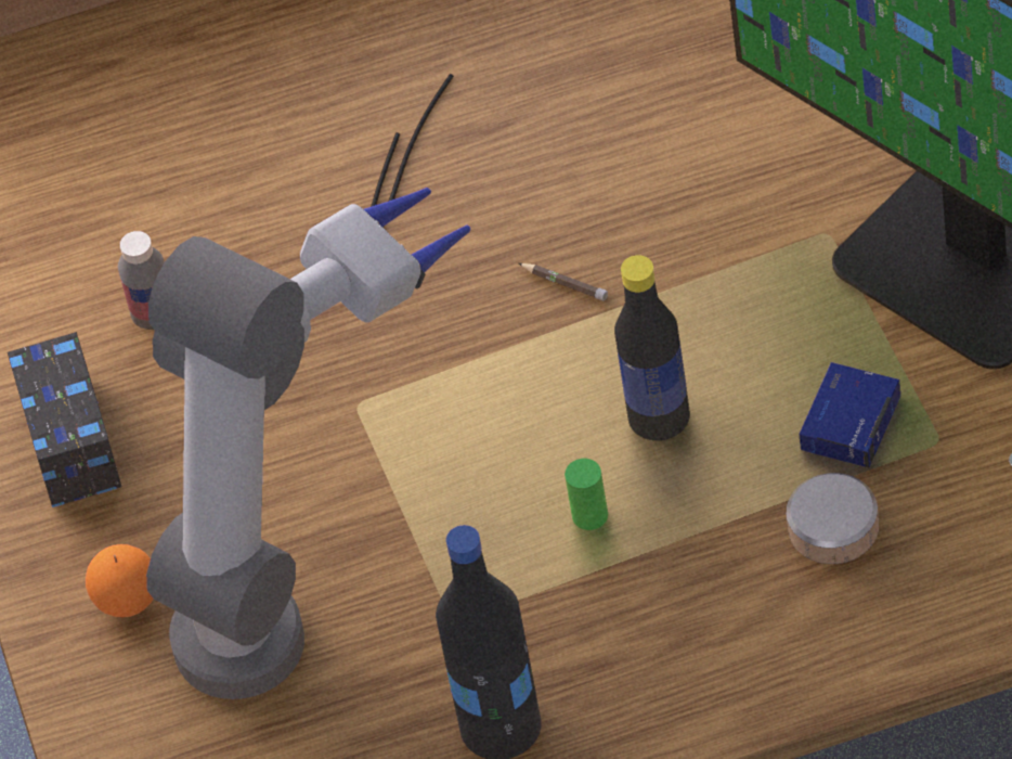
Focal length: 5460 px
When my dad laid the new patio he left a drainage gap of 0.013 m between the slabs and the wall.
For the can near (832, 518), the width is 0.08 m.
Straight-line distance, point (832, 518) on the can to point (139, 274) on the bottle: 0.73 m.
